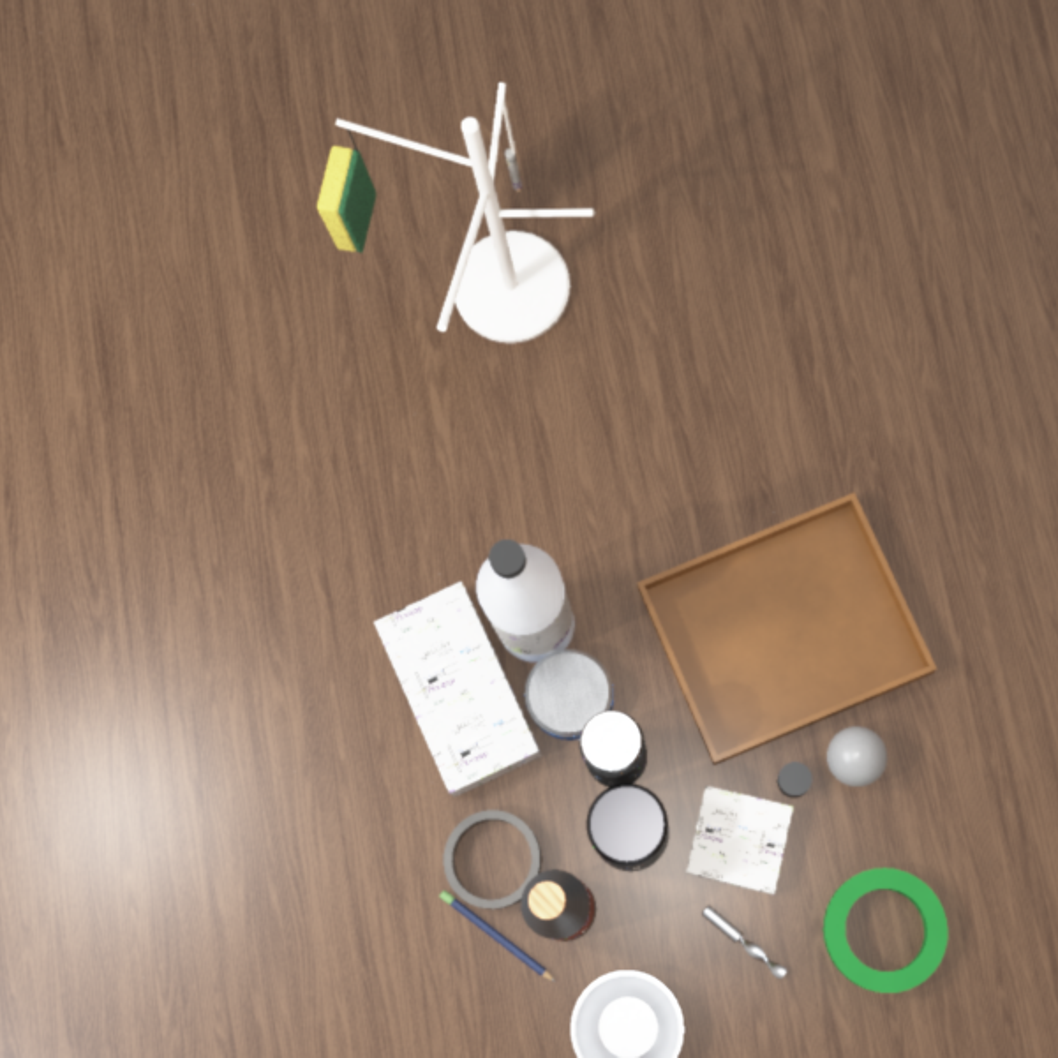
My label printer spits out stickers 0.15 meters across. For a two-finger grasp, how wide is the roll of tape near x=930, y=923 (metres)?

0.11 meters

